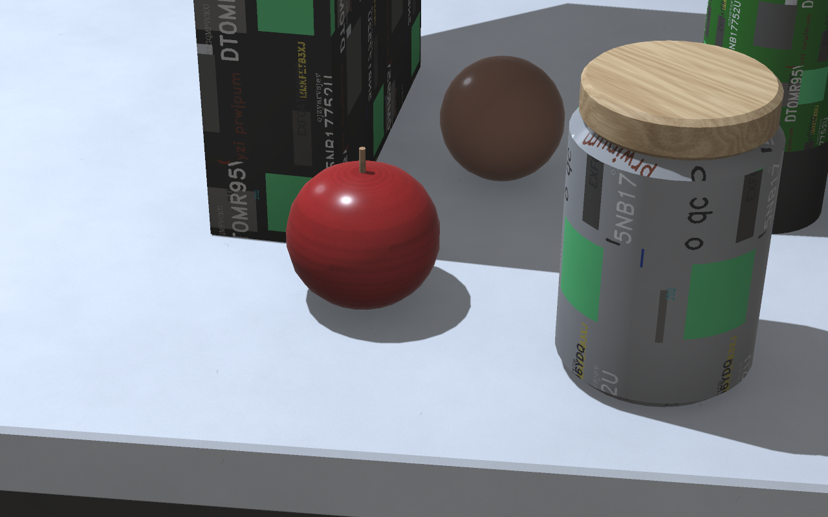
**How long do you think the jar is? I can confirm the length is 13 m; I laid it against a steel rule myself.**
It looks closer to 13 centimeters, so I'd double-check that 13 m.

